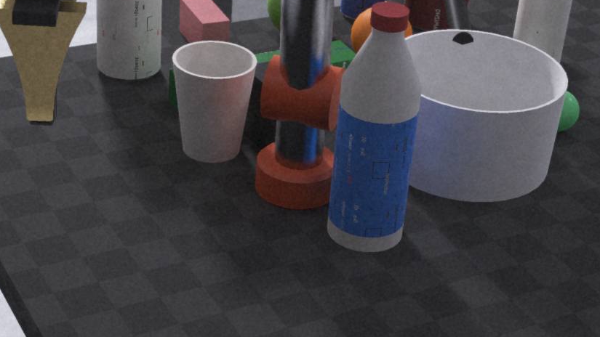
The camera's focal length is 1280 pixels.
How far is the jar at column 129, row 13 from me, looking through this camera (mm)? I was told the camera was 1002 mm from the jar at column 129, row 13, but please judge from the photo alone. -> 1274 mm
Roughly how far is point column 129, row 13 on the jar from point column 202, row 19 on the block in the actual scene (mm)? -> 114 mm
